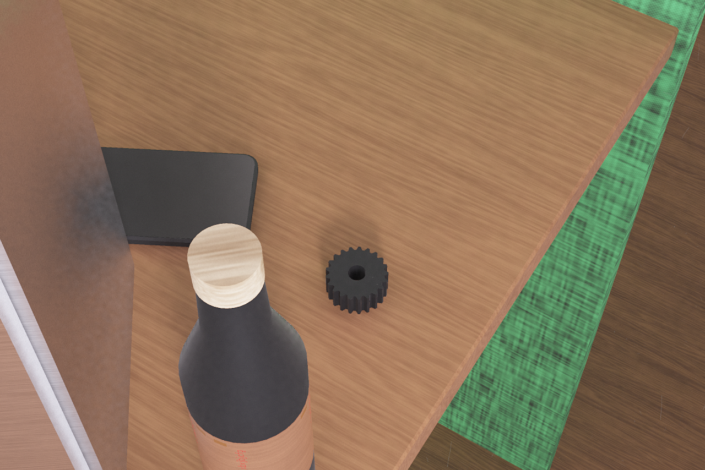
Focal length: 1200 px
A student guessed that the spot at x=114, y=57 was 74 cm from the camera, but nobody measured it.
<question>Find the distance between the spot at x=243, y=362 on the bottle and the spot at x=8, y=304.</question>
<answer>roughly 10.8 cm</answer>
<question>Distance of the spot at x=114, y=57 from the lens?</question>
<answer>Estimated at 84.8 cm.</answer>
